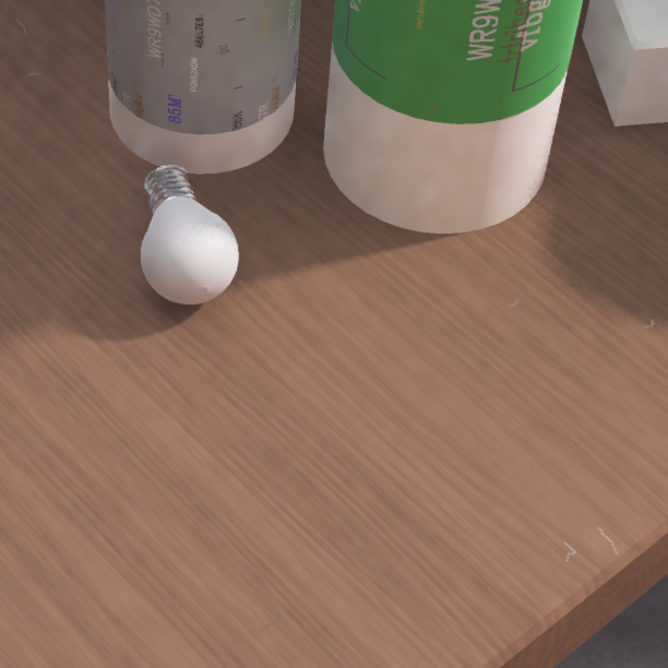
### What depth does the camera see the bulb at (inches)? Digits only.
17.7

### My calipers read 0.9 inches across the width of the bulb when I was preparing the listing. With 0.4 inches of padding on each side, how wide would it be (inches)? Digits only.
1.7

